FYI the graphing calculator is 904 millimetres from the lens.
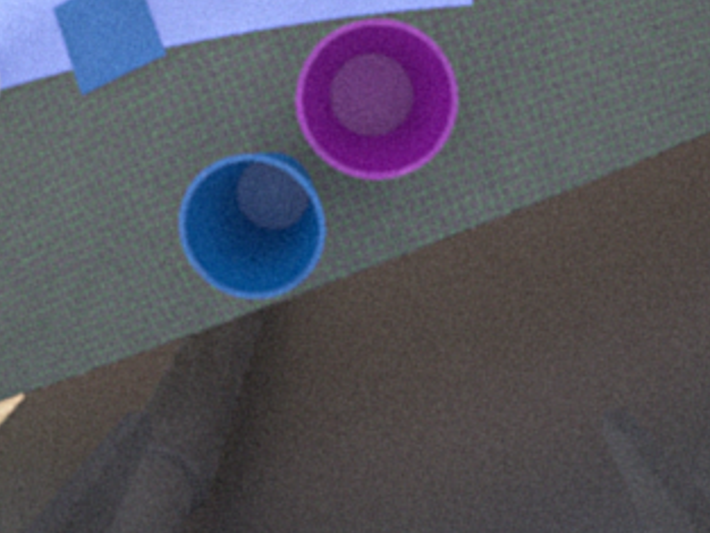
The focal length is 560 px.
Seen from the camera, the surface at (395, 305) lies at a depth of 769 millimetres.
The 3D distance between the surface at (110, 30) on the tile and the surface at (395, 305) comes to 529 millimetres.
